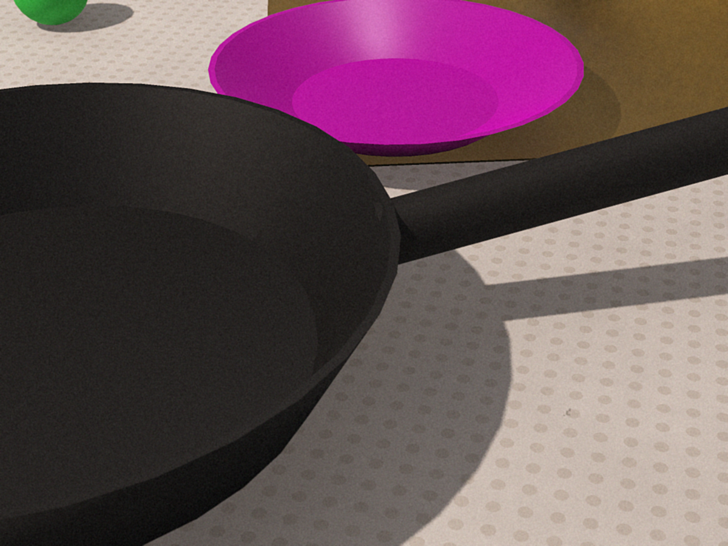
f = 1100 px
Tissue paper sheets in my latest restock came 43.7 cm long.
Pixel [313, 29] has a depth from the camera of 56.1 cm.
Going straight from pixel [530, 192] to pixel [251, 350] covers 10.4 cm.
